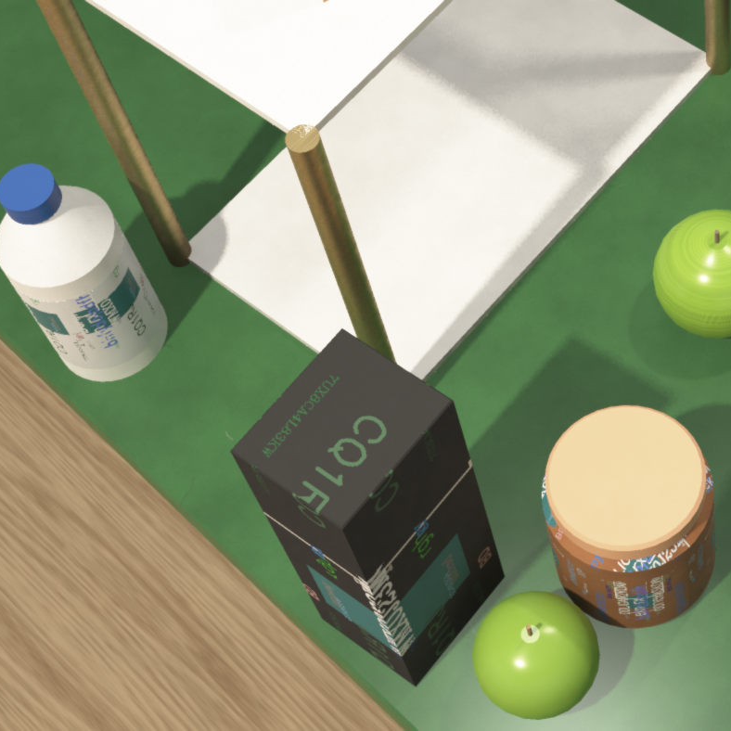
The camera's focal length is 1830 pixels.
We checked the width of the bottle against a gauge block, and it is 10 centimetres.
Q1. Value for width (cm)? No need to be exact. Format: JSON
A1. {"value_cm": 10}

